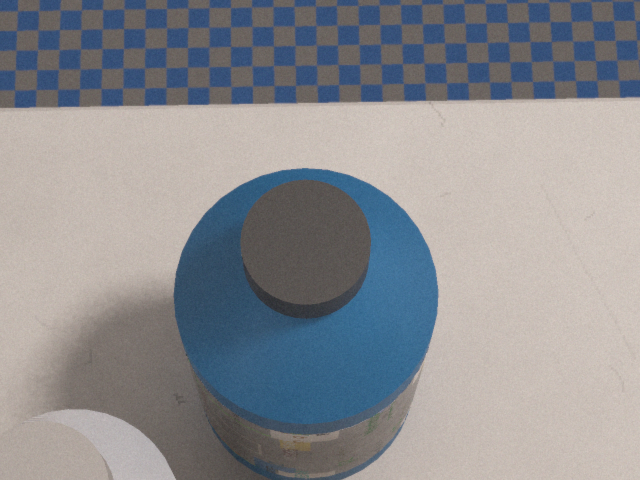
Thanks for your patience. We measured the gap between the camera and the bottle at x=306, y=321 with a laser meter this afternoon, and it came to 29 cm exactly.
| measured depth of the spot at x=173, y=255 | 39.6 cm |
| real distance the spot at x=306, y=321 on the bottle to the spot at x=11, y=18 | 84.2 cm |
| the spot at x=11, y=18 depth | 109 cm |
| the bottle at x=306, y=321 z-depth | 29 cm |
